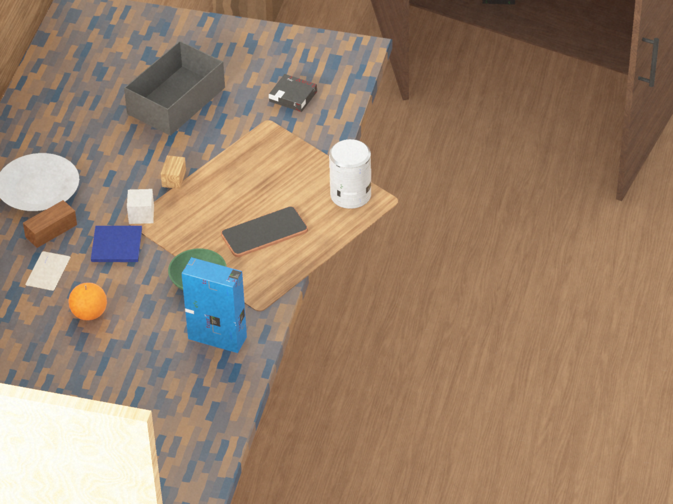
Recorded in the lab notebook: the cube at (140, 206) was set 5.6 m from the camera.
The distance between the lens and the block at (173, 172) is 5.7 m.
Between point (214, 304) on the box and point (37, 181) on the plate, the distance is 0.76 m.
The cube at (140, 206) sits 5.6 m from the camera.
